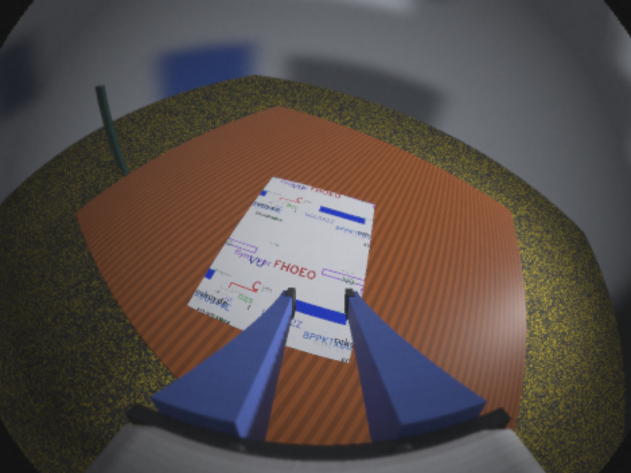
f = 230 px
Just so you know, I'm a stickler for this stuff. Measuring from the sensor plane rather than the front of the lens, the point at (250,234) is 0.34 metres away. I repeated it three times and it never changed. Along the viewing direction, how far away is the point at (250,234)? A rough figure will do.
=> The distance from the camera to the point at (250,234) is 0.34 metres.
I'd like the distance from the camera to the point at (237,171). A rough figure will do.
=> The z-distance from the camera to the point at (237,171) is 0.44 metres.
